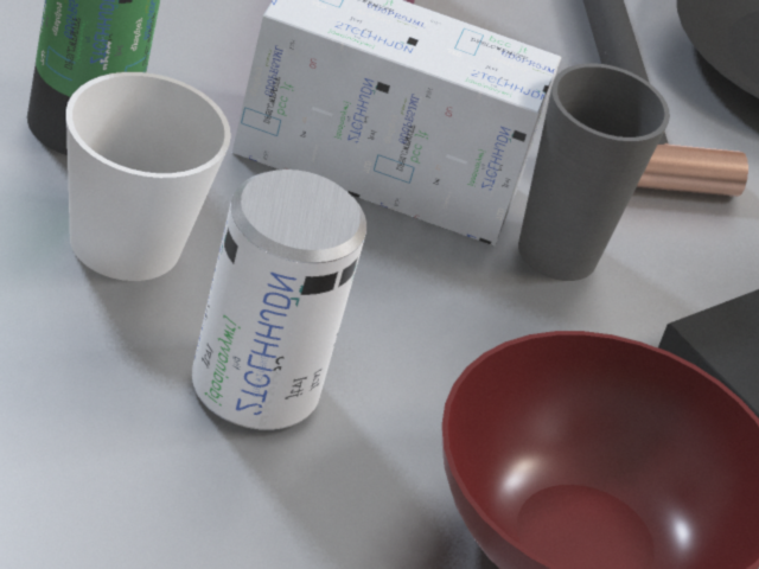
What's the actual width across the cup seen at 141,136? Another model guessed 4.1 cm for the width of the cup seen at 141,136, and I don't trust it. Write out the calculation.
Distance from the camera ≈ 125.2 cm
Edges: (68, 176), (215, 176)
Size in pixels = 215 − 68 = 147 px
Focal length ≈ 2460 px
Physical size = distance from the camera × size in pixels / focal length = 125.2 × 147 / 2460 = 7.5 cm
